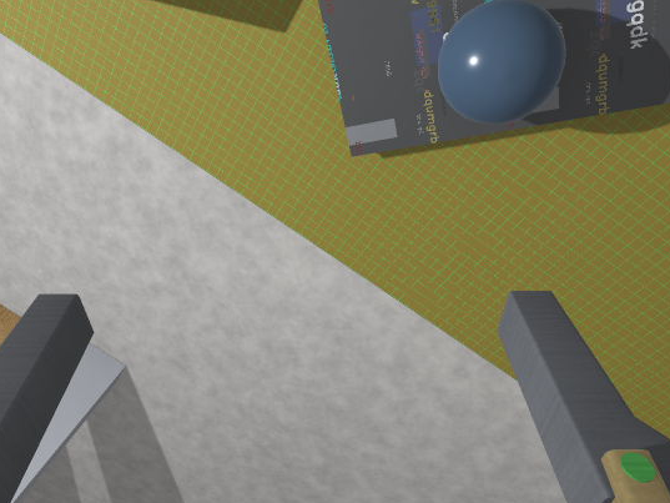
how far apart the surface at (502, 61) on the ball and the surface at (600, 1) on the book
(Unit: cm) 9.1 cm
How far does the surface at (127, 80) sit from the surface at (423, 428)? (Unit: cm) 147.9 cm
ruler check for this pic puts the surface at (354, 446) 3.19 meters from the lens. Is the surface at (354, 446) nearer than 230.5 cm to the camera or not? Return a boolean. false
